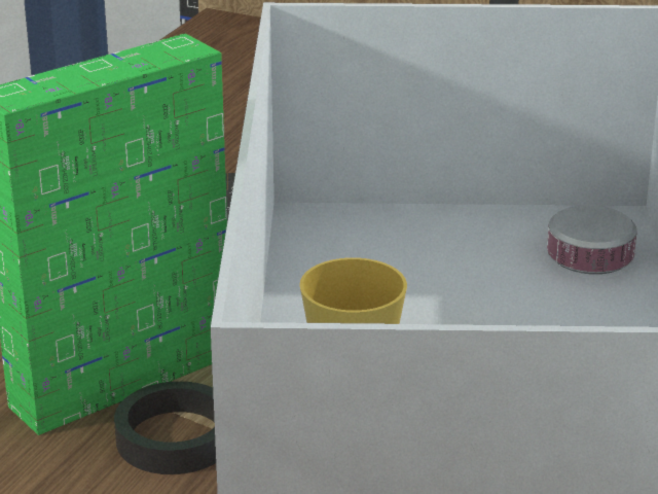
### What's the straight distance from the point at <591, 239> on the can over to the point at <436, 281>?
154 mm

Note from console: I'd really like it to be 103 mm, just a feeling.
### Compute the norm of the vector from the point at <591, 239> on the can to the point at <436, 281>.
154 mm

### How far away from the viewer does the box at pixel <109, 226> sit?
1326 mm

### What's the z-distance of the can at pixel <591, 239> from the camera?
1579 mm

